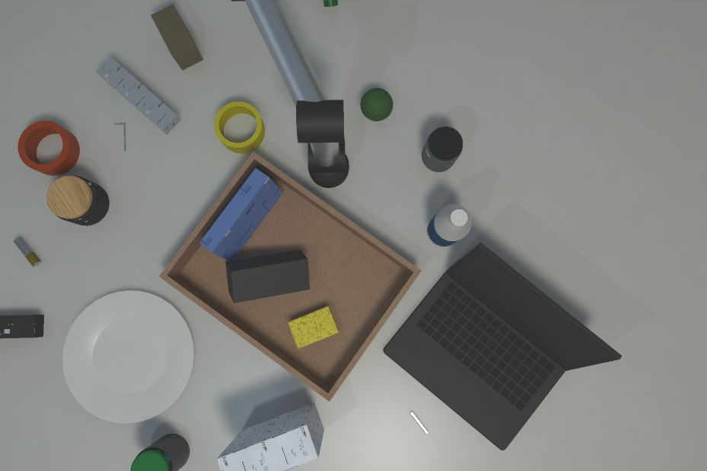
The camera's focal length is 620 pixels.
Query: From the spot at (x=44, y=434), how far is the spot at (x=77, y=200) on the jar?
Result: 47 centimeters
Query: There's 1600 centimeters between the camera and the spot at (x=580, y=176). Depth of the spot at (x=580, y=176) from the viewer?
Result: Roughly 128 centimeters. The 1600 centimeters figure must have the wrong number or unit.
